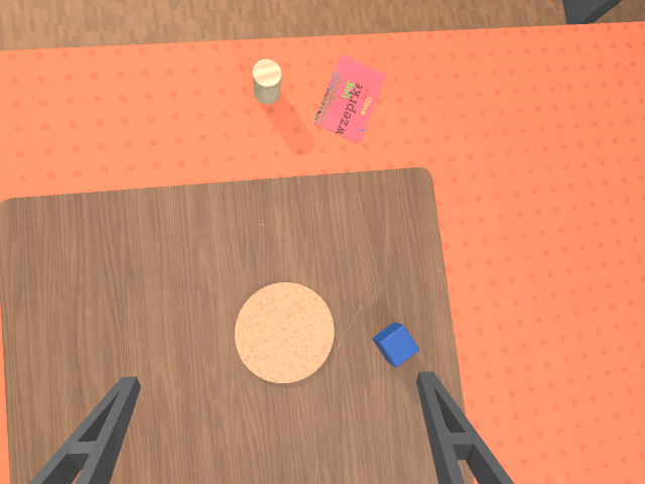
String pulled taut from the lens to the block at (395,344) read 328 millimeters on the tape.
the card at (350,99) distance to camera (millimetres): 369
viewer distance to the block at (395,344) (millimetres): 328
